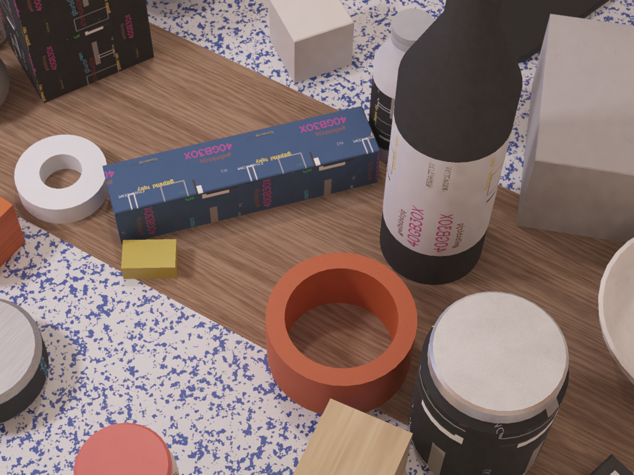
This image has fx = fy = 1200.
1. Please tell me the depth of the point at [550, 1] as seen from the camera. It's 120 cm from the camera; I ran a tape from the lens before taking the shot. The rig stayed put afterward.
120 cm.
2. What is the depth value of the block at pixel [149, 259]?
102.1 cm.
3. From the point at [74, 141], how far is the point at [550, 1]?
48.9 cm.
